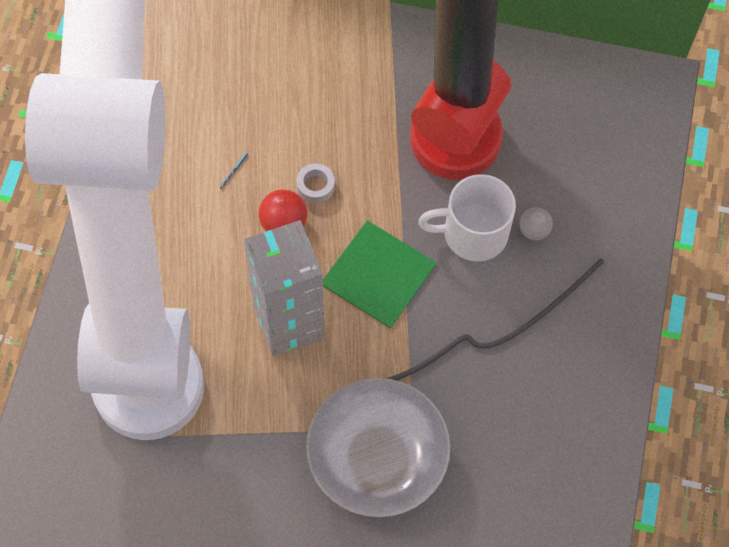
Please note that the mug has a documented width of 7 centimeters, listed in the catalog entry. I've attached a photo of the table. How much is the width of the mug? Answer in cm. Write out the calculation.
Actual size = 7.0 cm (your figure)
No estimate is needed, so the answer is 7.0 cm.
